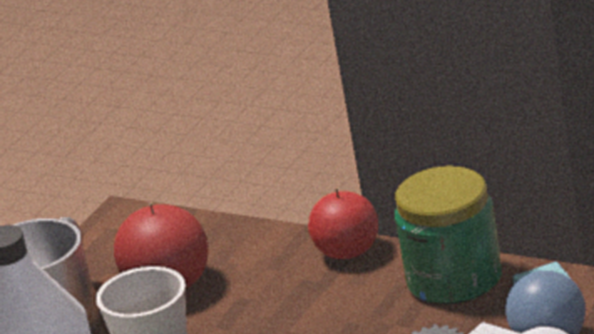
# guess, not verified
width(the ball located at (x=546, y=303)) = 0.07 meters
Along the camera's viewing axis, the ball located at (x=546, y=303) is 2.22 meters out.
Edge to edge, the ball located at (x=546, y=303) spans 0.06 meters.
